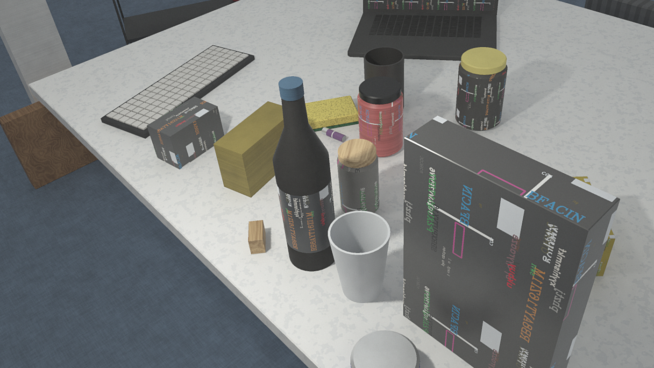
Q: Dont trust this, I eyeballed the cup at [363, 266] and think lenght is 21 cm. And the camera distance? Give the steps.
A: Real span ~ 12.7 cm
Endpoints: (349, 299), (362, 210)
Span in pixels = sqrt((362 - 349)**2 + (299 - 210)**2) = 90 px
Focal length ~ 590 px
Depth = focal length * real span / span in pixels = 590 * 12.7 / 90 = 83.3 cm
